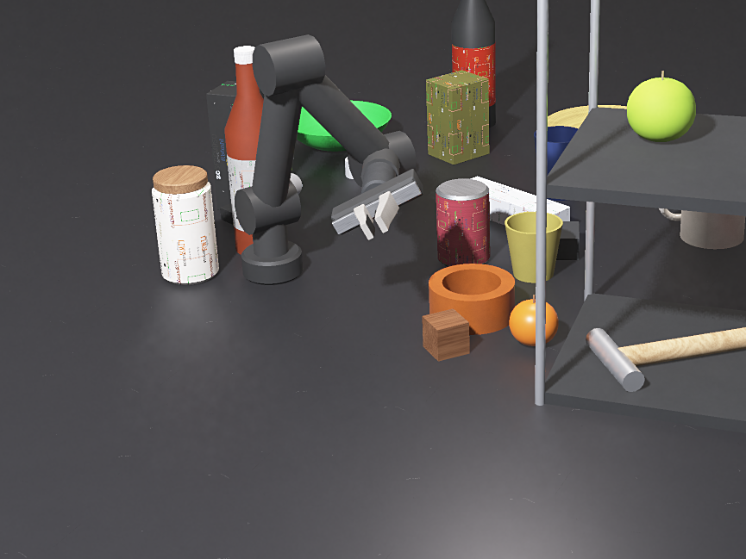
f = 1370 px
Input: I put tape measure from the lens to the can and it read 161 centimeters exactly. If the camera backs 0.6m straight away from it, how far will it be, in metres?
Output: 2.21m
